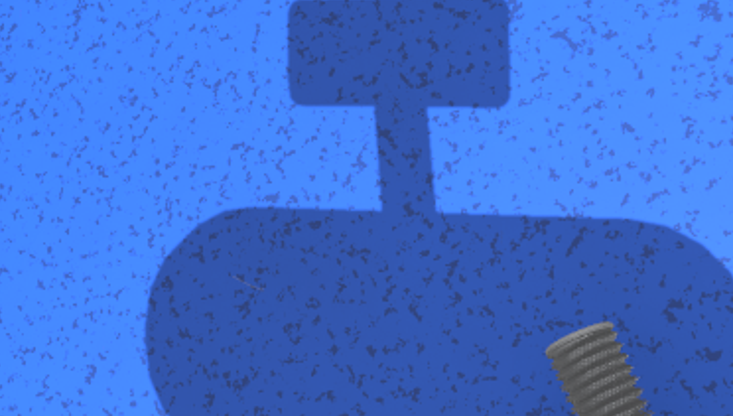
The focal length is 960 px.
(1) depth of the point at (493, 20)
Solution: 29.9 cm
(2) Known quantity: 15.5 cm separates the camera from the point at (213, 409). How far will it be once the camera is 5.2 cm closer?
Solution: 10.3 cm
